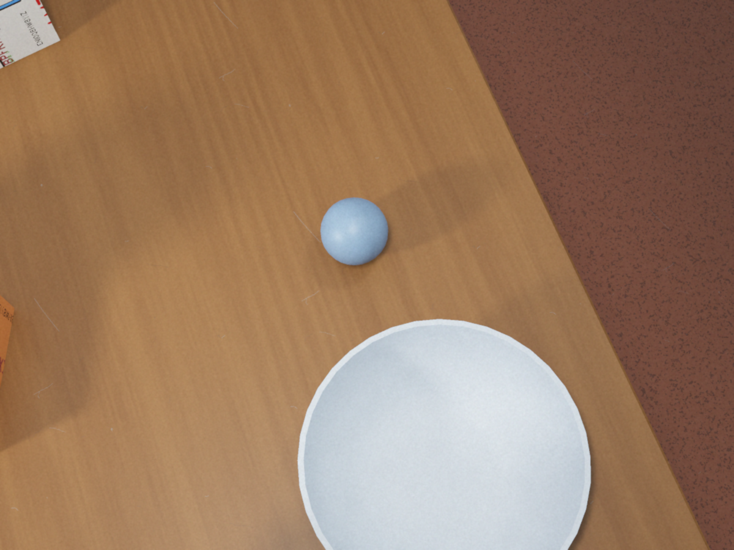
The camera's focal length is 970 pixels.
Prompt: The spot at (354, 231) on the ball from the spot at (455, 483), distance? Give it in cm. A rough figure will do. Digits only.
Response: 15

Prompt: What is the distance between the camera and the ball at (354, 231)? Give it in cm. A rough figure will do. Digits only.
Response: 55

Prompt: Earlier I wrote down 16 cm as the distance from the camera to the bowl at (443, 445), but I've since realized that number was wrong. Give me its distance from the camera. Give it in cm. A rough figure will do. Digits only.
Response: 54

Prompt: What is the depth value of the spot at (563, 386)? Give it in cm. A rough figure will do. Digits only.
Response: 52

